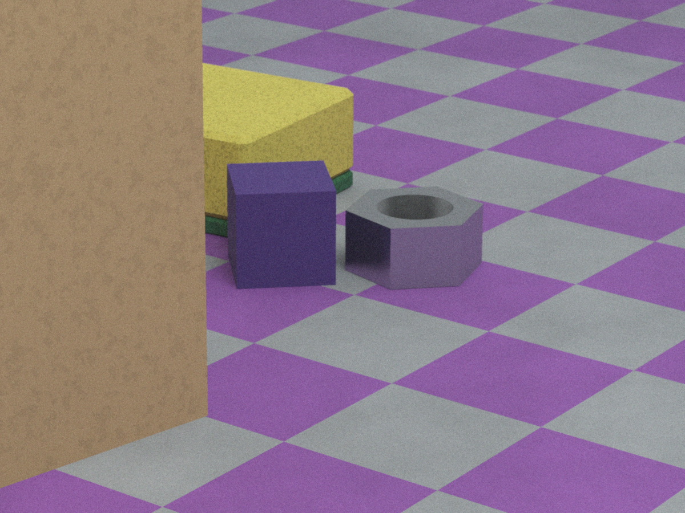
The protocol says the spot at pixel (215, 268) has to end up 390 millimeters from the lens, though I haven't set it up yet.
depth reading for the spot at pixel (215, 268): 775 millimeters.
